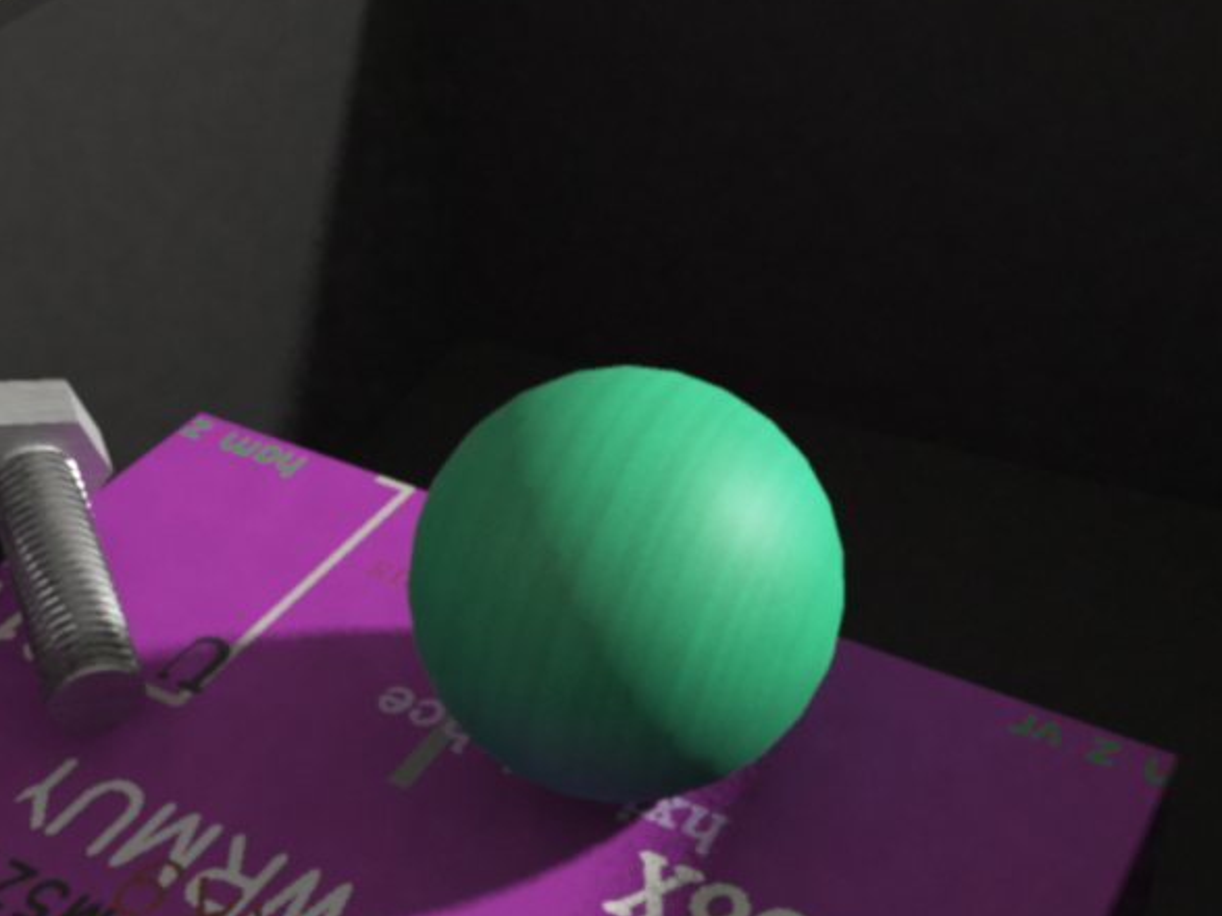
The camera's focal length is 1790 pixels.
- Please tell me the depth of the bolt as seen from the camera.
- 30.7 cm.
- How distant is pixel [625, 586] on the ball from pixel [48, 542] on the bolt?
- 12.1 cm.
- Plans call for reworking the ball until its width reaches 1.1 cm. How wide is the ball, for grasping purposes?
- 6.3 cm.
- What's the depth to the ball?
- 24.4 cm.
